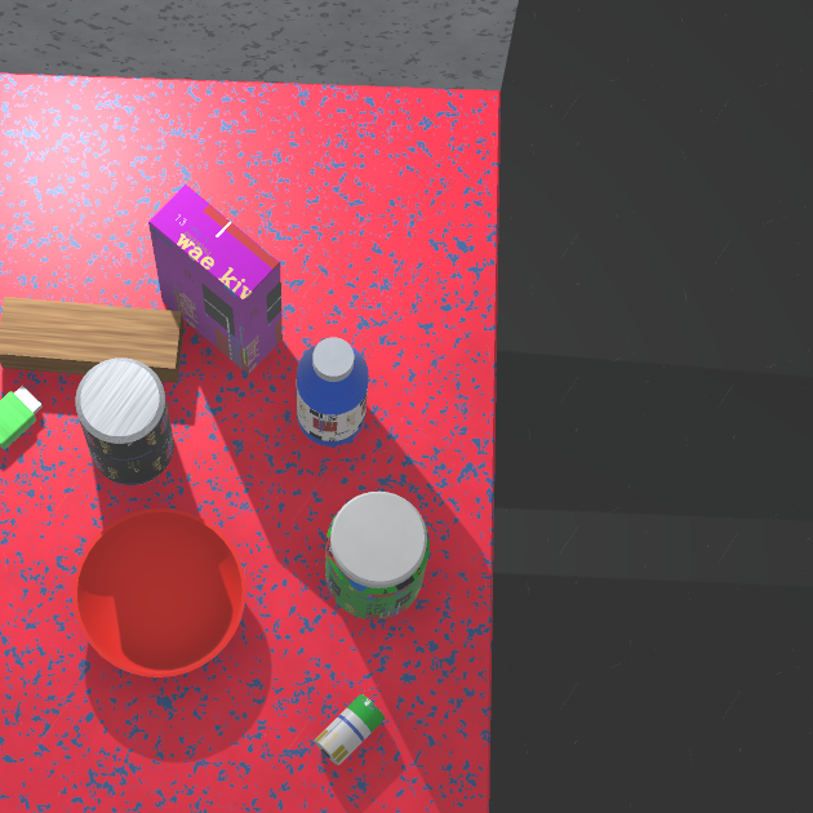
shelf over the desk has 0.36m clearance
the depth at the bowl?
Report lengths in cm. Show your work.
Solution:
Real size ≈ 13.0 cm
Endpoints: (74, 592), (245, 592)
Apparent size = 245 - 74 = 171 px
Focal length ≈ 2150 px
Distance from the camera = focal length × real size / apparent size = 2150 × 13.0 / 171 = 163.5 cm
